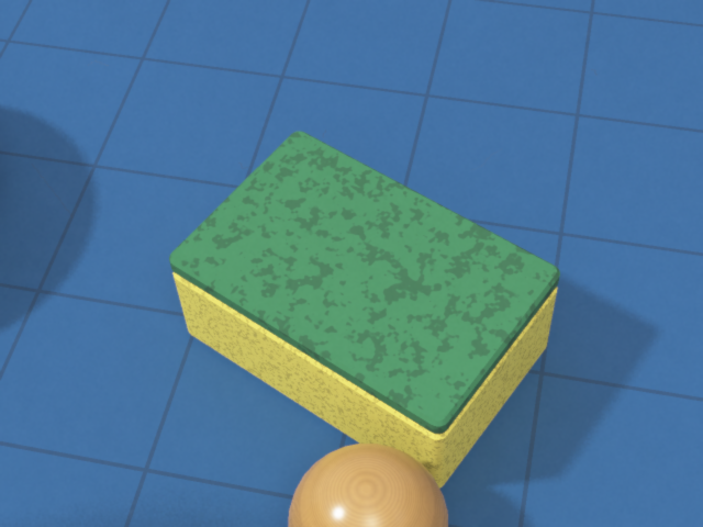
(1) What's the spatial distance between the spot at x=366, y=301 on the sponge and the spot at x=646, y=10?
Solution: 18.7 cm
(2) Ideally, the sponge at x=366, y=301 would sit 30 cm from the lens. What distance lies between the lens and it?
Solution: 30.9 cm
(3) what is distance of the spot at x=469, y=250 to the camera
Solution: 31.8 cm
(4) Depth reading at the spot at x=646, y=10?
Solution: 42.7 cm
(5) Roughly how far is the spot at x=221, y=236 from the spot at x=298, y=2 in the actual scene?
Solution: 14.5 cm
